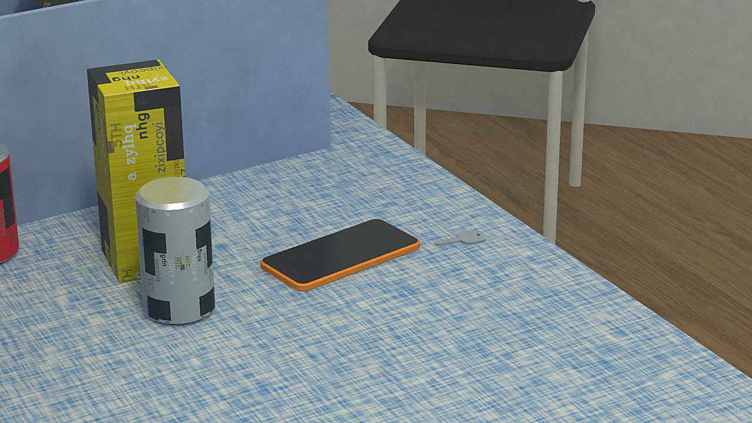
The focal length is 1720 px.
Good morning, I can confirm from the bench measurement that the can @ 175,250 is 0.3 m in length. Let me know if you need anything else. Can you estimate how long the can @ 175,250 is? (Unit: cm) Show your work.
Real span ~ 30.0 cm (as stated)
Answer: 30.0 cm
